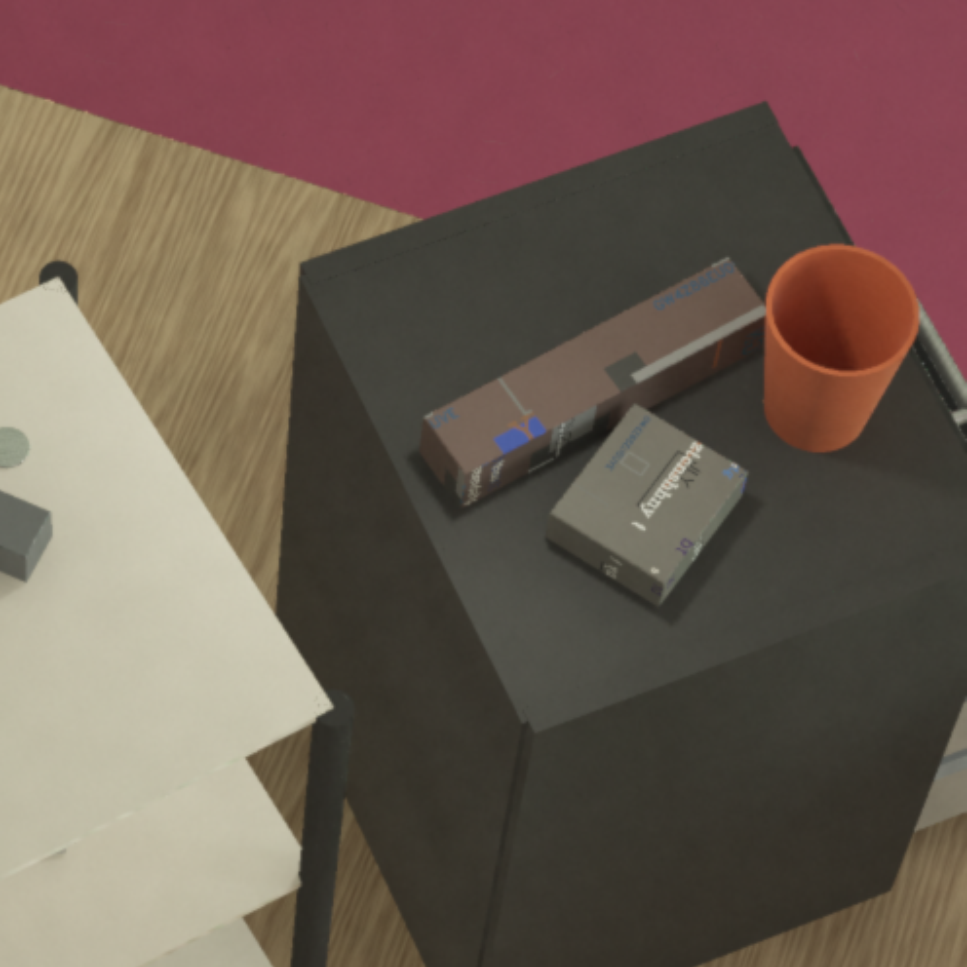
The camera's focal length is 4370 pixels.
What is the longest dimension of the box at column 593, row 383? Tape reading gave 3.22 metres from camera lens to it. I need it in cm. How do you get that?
Distance from the camera ≈ 322.0 cm, as given
Opposite edges: (431, 468), (756, 295)
Apparent size = √((756 - 431)² + (468 - 295)²) = 368 px
Real size = distance from the camera · apparent size / focal length = 322.0 · 368 / 4370 = 27.1 cm
